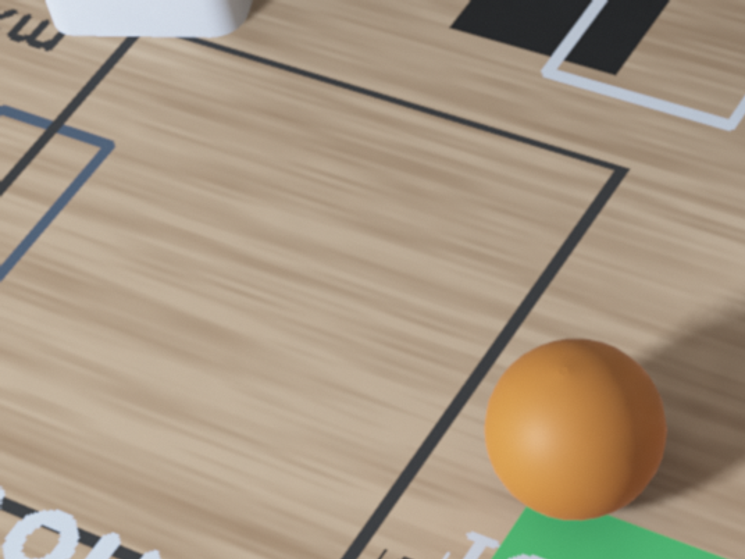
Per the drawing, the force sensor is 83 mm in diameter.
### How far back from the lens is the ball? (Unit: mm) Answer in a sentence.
That's 605 mm.

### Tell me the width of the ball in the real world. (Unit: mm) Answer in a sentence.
My estimate is 42 mm.

